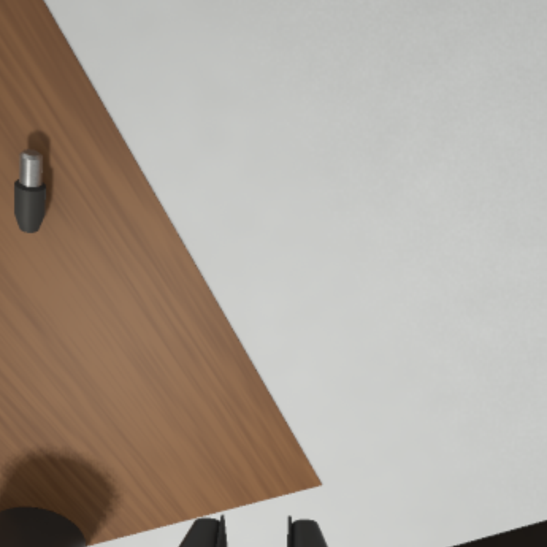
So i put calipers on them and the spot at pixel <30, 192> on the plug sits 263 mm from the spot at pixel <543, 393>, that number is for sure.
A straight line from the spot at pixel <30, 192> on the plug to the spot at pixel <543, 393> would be 263 mm long.
